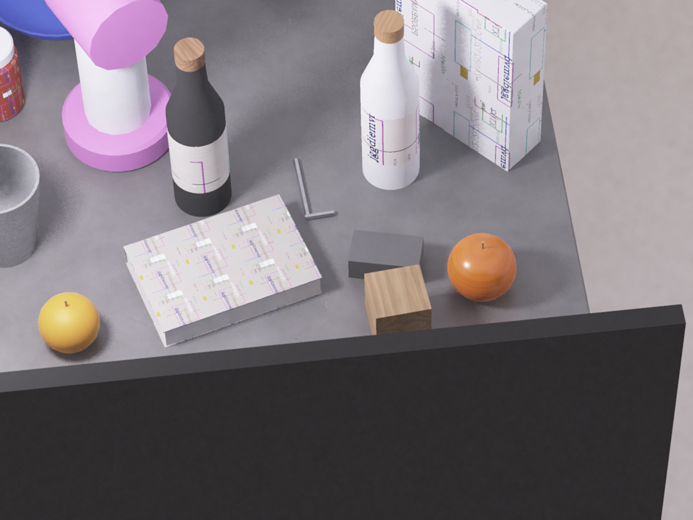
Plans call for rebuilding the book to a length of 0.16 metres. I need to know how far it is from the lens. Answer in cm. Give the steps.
Actual span ≈ 17.4 cm
Edges: (142, 298), (303, 242)
Span in pixels = √((303 - 142)² + (298 - 242)²) = 170 px
Focal length ≈ 2880 px
Depth = focal length · actual span / span in pixels = 2880 · 17.4 / 170 = 294.8 cm
